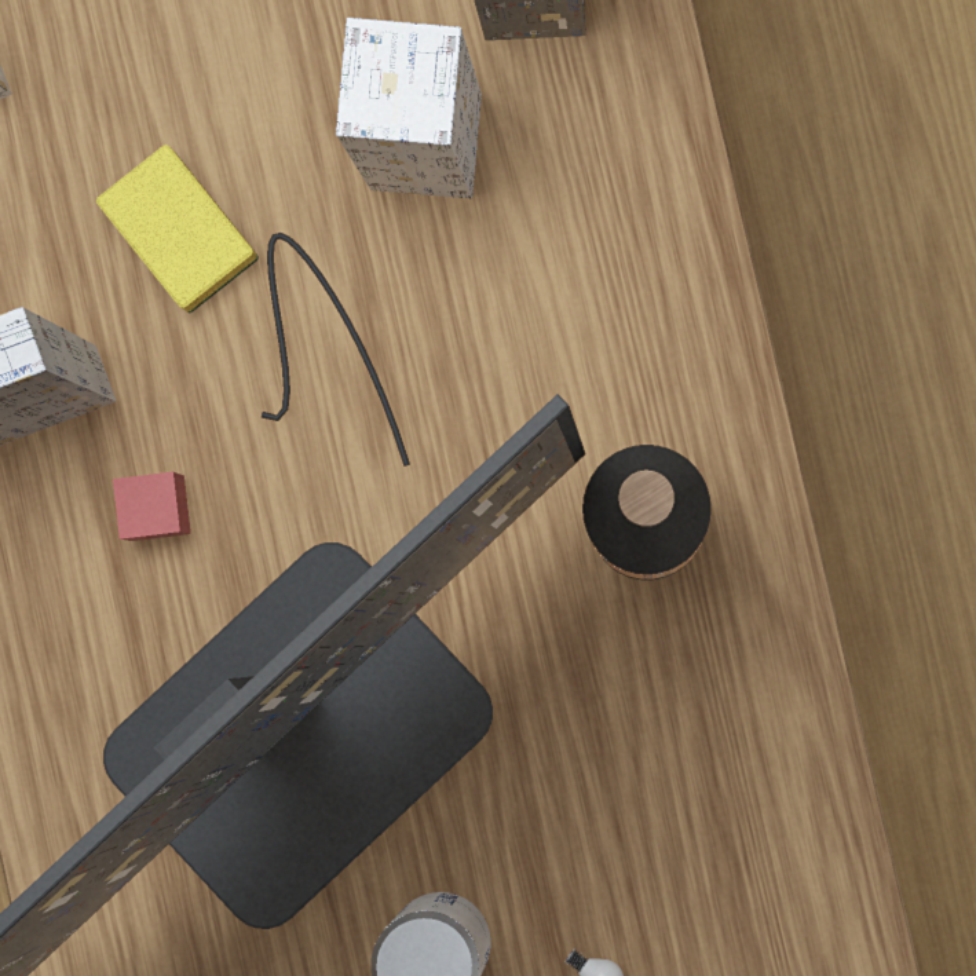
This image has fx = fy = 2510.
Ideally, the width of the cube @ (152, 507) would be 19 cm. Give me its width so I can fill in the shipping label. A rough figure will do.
Just about 4 cm.
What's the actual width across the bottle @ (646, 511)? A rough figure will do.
8 cm wide.
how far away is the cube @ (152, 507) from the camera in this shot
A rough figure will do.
162 cm from the camera.
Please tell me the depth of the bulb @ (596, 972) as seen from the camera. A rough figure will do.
162 cm, roughly.
